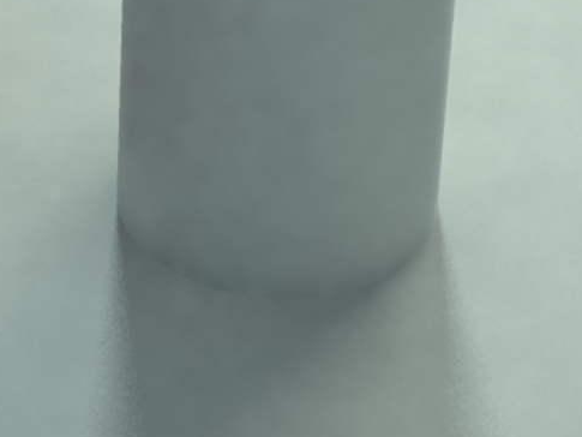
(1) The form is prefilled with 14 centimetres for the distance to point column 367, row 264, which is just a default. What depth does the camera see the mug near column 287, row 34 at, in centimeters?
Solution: 84.7 centimetres.
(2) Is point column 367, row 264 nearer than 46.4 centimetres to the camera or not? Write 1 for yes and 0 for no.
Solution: 0
